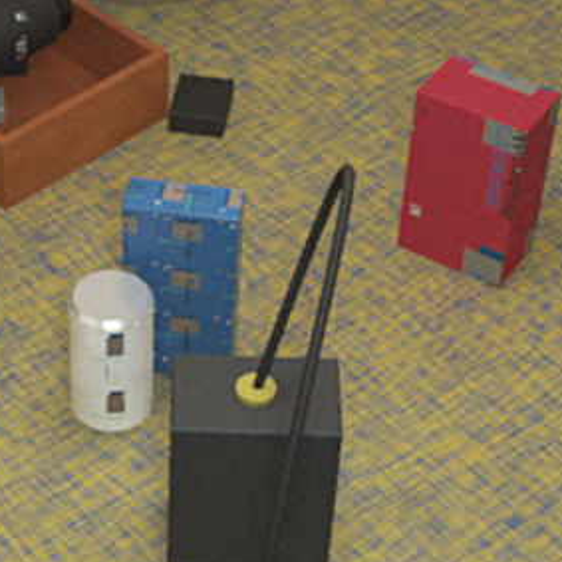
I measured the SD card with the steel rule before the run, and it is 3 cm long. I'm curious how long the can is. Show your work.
Depth ≈ 151.7 cm
Edges: (110, 271), (110, 429)
Size in pixels = 429 - 271 = 158 px
Focal length ≈ 1930 px
True size = depth * size in pixels / focal length = 151.7 * 158 / 1930 = 12.4 cm
